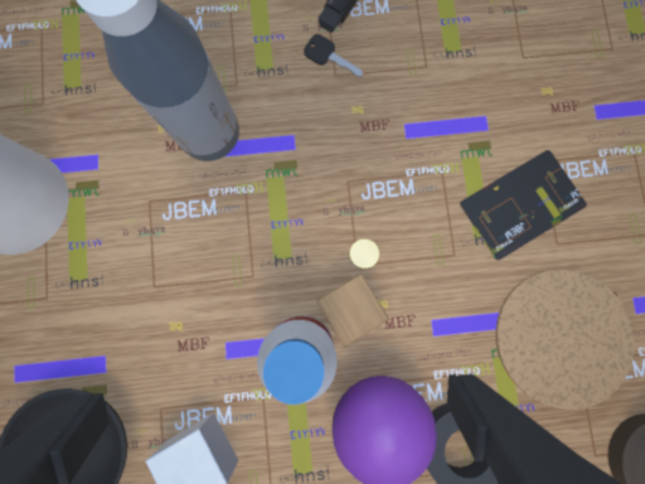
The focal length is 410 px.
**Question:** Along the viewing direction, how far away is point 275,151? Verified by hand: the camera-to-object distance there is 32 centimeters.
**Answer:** 32 centimeters

